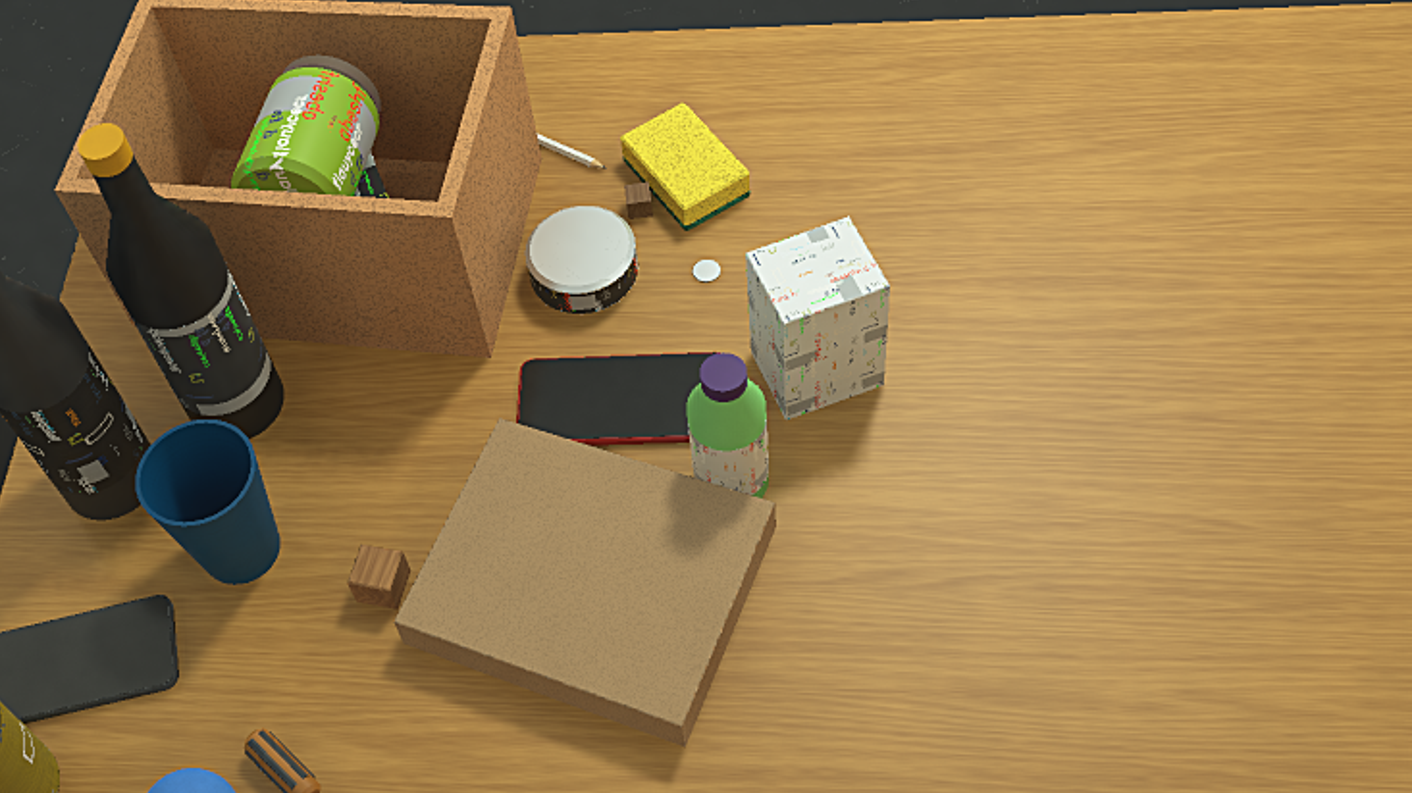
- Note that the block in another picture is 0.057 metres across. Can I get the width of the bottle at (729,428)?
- 0.05 metres
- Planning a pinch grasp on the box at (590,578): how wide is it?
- 0.212 metres
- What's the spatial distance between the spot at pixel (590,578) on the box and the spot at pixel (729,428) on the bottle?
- 0.138 metres
